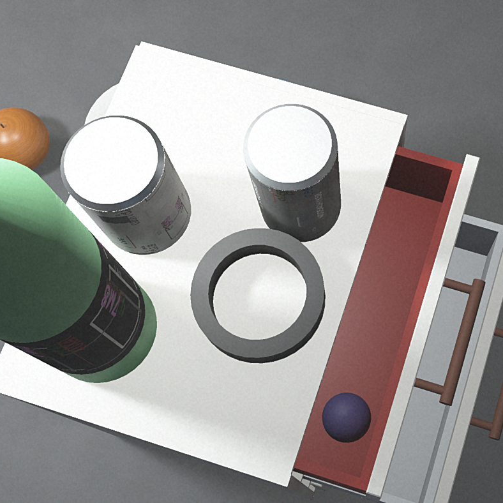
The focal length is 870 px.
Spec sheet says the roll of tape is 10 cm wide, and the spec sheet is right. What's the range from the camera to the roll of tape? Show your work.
Physical size: about 10.0 cm (as stated)
Opposite edges: (191, 305), (323, 286)
Size in pixels = sqrt((323 - 191)^2 + (305 - 286)^2) = 133 px
Depth = focal length * physical size / size in pixels = 870 * 10.0 / 133 = 65.4 cm
